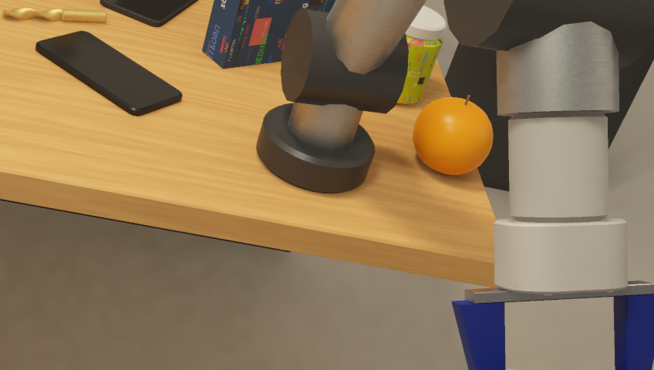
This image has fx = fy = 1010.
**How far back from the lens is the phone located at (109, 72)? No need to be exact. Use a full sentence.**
Relative to the camera, the phone located at (109, 72) sits at a depth of 97 cm.

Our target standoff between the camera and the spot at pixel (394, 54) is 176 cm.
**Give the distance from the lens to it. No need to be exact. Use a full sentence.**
The spot at pixel (394, 54) has a depth from the camera of 87 cm.

